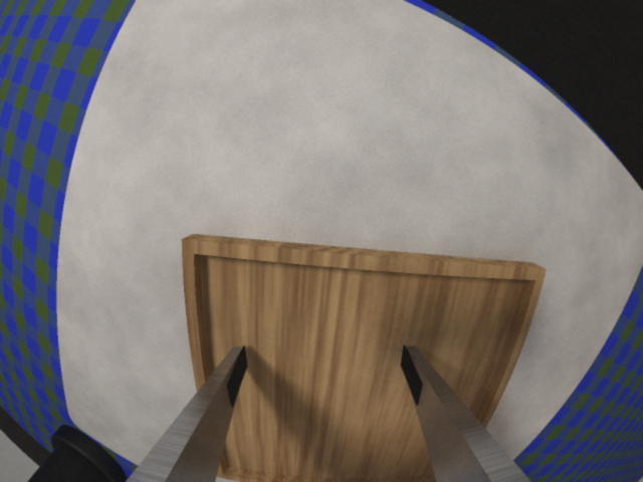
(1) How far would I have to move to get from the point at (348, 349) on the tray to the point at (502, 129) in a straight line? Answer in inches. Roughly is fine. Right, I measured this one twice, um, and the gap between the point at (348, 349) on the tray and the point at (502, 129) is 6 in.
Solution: 6
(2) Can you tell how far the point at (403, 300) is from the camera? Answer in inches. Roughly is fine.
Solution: 6
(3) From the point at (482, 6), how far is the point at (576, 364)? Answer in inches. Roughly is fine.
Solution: 62
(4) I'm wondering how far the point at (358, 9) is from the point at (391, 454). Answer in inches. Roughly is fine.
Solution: 12
